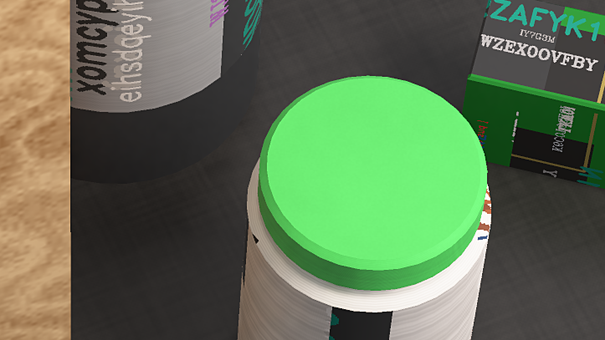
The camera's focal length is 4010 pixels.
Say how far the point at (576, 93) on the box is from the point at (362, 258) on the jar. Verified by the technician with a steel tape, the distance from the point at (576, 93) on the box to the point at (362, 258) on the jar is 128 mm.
According to the information above, 128 mm.
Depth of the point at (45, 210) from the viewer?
1012 mm from the camera.
